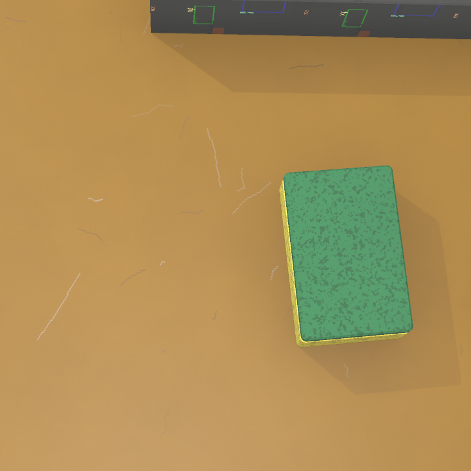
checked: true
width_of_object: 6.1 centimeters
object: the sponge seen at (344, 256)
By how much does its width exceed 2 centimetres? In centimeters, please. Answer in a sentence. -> It works out to 4.1 centimetres.
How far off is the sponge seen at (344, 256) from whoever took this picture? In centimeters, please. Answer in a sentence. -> That's 56.4 centimetres.
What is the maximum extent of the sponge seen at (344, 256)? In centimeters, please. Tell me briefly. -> 9.2 centimetres.
